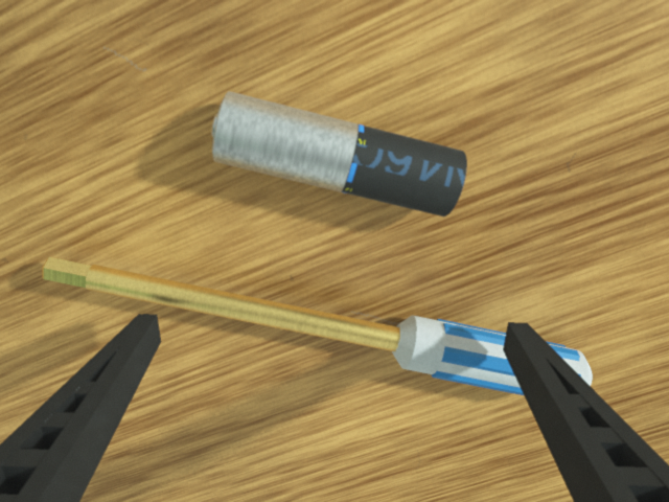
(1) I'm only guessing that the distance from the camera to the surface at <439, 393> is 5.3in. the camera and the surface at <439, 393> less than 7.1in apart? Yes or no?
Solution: yes
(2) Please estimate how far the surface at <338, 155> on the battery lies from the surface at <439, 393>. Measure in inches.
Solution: 3
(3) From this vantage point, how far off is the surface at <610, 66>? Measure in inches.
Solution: 4.1
